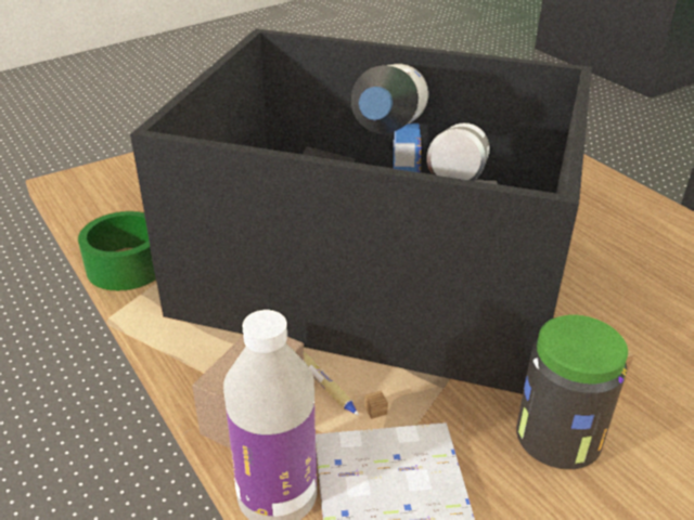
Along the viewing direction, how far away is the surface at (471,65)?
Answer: 852 mm
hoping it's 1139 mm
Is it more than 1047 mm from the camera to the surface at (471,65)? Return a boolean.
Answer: False
